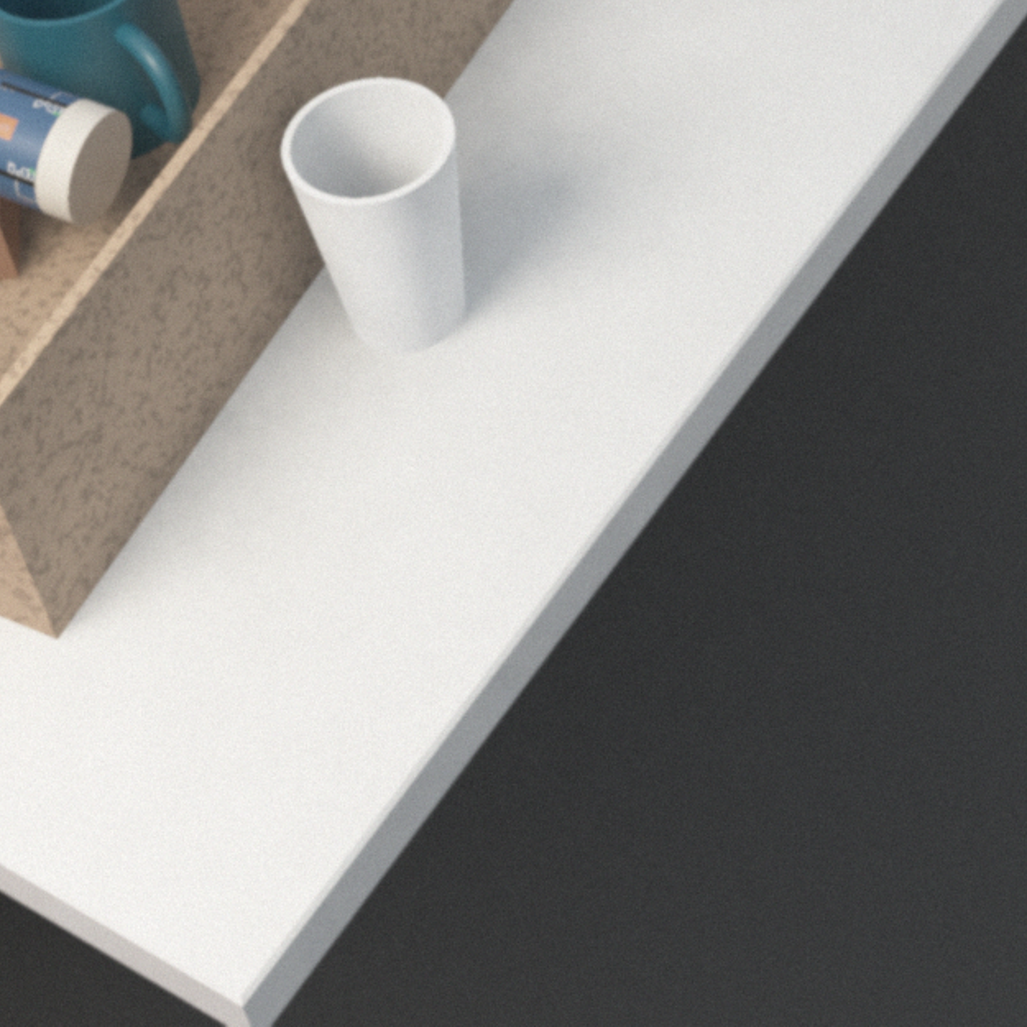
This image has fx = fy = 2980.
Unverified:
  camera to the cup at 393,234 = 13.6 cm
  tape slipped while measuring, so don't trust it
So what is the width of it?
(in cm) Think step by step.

Distance ≈ 111.7 cm
Edge pixels: (319, 244), (457, 185)
Apparent size = √((457 - 319)² + (244 - 185)²) = 150 px
True size = distance · apparent size / focal length = 111.7 · 150 / 2980 = 5.6 cm
